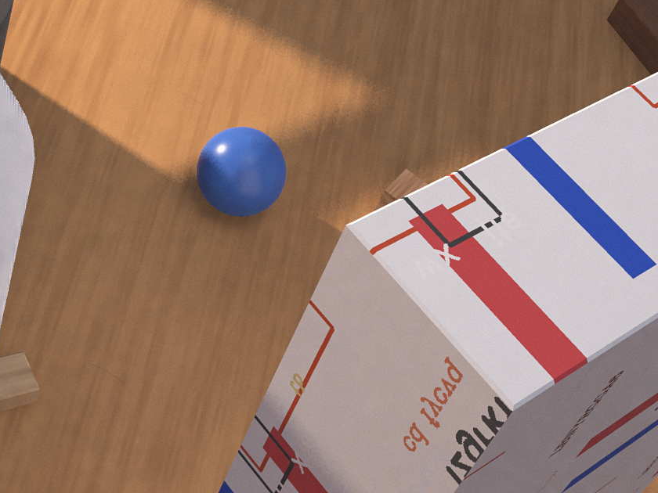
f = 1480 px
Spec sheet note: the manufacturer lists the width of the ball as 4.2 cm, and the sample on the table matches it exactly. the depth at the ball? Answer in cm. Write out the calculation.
Actual size = 4.2 cm (your figure)
Edge pixels: (197, 171), (285, 171)
Size in the image = 285 − 197 = 88 px
Distance from the camera = focal length × actual size / size in the image = 1480 × 4.2 / 88 = 70.6 cm
